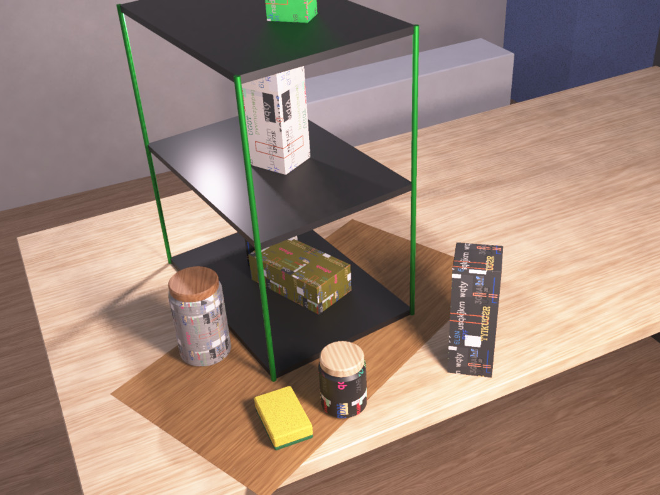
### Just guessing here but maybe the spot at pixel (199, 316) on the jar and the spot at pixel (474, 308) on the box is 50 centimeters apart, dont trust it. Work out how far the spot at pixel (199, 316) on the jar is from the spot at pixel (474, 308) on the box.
41.2 centimeters.

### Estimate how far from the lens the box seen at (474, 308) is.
112.1 centimeters.

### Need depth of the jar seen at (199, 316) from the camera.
117.4 centimeters.

